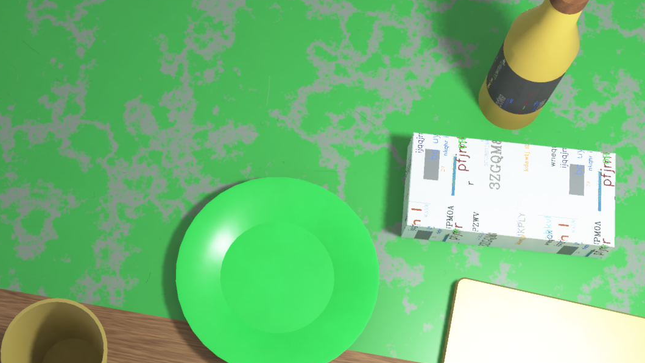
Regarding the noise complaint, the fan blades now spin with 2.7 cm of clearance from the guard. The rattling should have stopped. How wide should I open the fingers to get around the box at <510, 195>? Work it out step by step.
Distance: about 103.3 cm
Endpoints: (505, 248), (516, 143)
Span in the image = sqrt((516 - 505)^2 + (248 - 143)^2) = 106 px
Focal length: about 1140 px
Real span = distance * span in the image / focal length = 103.3 * 106 / 1140 = 9.6 cm
